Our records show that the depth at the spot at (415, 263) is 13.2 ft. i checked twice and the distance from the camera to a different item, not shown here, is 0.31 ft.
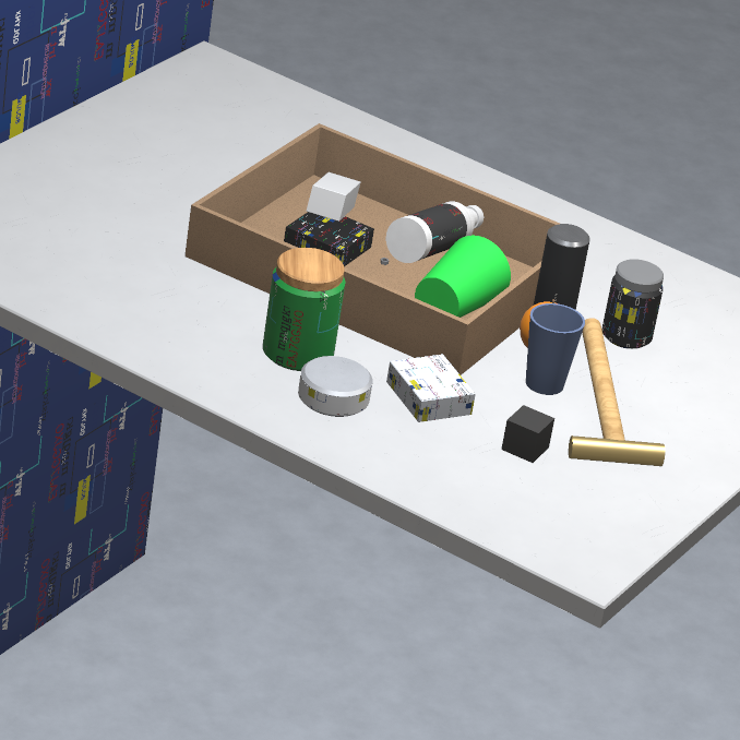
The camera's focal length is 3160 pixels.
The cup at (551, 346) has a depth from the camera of 12.3 ft.
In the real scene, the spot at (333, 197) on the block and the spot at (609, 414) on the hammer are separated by 1.6 ft, point to point.
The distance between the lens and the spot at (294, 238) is 13.1 ft.
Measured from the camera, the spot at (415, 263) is 13.2 ft away.
